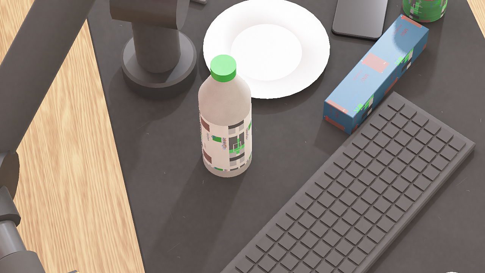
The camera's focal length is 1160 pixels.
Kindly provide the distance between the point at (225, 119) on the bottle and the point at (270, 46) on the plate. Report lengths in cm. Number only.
25
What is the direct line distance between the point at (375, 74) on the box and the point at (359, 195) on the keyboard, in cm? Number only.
17
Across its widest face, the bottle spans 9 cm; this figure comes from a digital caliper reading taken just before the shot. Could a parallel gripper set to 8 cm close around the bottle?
no
